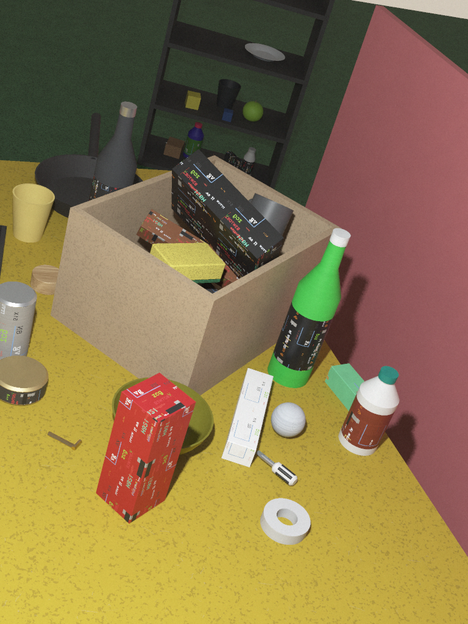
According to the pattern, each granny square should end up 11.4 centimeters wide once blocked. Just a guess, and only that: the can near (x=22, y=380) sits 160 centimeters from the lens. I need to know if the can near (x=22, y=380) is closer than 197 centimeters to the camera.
yes
